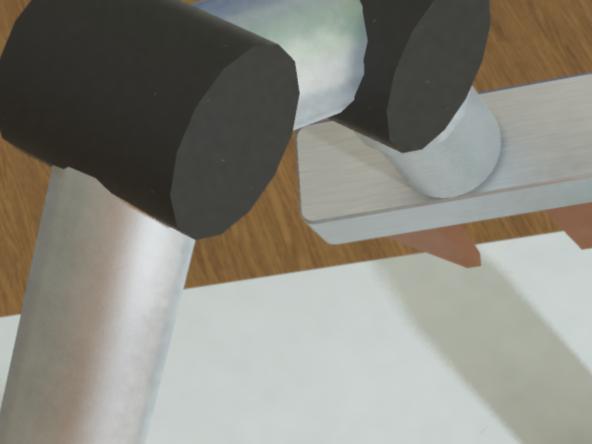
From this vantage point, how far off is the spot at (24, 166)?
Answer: 2.937 m, roughly.
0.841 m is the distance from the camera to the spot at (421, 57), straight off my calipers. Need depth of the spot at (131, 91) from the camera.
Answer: That's 0.74 m.
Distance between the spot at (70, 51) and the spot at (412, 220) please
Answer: 0.297 m
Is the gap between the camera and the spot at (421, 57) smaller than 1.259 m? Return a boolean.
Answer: true
